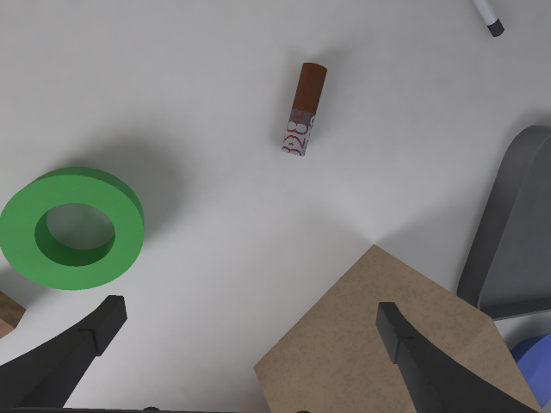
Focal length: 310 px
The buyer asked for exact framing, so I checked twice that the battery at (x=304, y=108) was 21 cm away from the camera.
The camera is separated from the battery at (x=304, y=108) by 21 cm.
